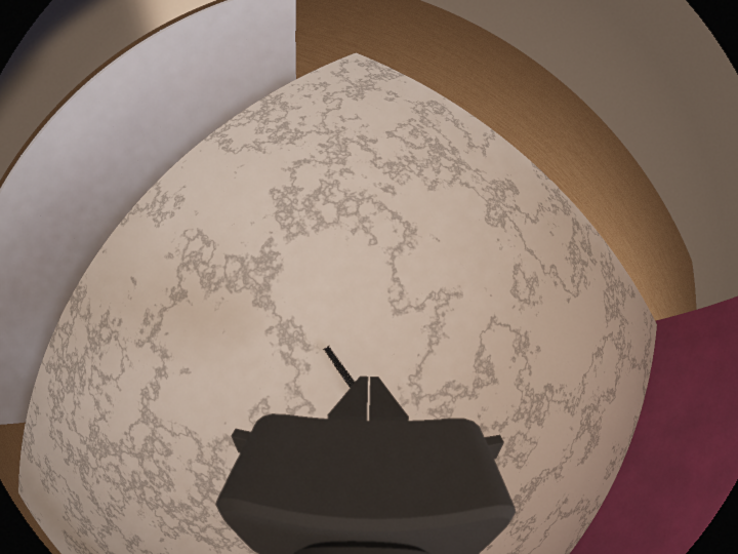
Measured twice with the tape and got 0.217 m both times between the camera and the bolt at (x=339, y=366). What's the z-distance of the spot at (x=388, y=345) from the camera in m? 0.238 m
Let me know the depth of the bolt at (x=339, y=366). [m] 0.217 m
